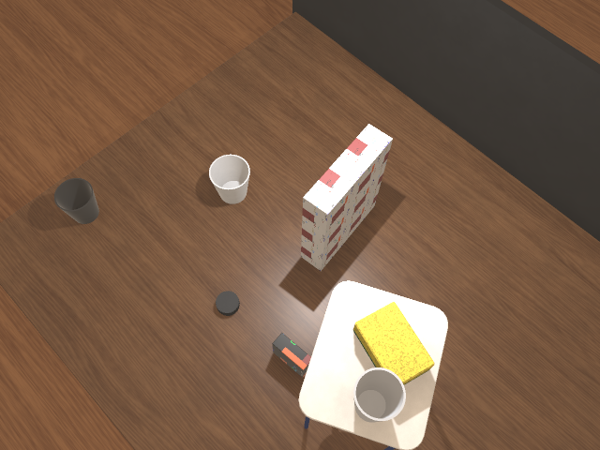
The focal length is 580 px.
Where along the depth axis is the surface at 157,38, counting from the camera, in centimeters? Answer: 275.7 cm
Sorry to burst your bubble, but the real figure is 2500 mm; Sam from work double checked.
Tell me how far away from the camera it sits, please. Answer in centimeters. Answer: 250 cm
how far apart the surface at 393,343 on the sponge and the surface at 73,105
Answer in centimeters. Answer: 198.6 cm
